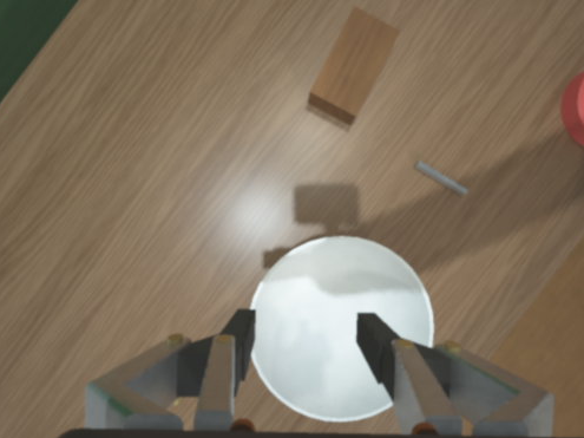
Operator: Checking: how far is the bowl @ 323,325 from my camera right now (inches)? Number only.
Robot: 11.3
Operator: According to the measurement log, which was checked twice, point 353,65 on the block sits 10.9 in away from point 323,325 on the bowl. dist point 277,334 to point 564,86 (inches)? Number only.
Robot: 16.7
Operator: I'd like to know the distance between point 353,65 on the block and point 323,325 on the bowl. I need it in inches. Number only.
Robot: 10.9
